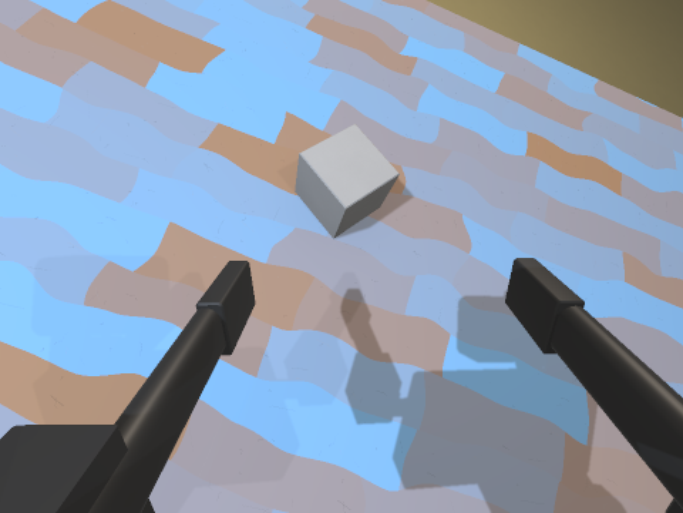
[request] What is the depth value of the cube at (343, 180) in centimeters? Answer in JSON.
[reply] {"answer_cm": 22.4}
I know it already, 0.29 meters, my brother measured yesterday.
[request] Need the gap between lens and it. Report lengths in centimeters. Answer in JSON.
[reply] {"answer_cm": 29}
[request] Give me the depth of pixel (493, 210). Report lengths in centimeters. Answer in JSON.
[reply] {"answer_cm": 39.1}
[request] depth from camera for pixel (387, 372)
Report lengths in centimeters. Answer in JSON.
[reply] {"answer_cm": 30.4}
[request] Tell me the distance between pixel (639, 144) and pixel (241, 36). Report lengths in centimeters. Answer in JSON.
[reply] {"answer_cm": 56.6}
